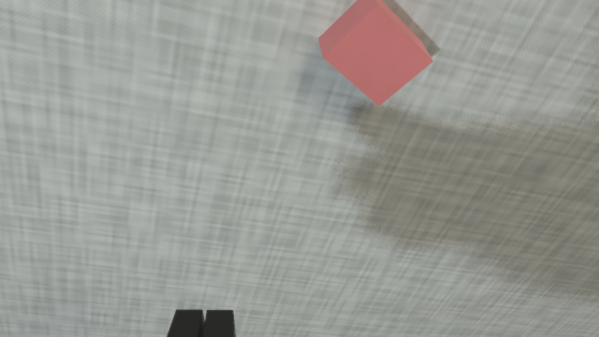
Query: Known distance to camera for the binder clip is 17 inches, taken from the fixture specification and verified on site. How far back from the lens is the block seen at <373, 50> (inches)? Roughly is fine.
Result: 8
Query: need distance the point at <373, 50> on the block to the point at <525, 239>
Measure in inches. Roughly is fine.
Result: 7
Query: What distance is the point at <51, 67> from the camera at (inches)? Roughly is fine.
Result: 9
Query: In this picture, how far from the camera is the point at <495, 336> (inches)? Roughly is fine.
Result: 16
